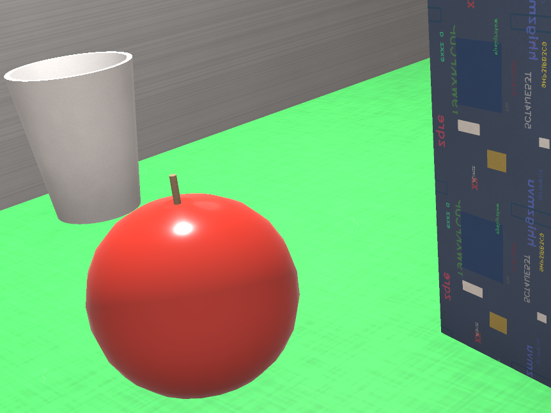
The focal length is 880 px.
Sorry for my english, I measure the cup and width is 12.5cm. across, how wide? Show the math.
Physical size = 12.5 cm, as given
So the width is 12.5 cm.
